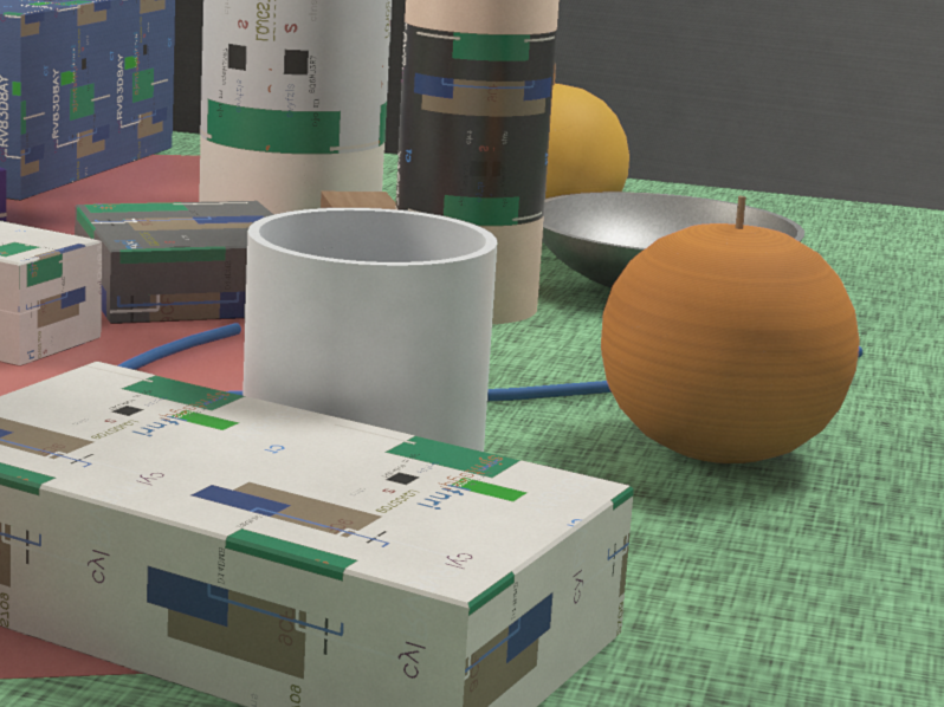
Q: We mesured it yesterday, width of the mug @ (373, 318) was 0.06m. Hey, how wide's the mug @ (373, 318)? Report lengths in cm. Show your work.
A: Real span = 6.0 cm (given)
So the width is 6.0 cm.
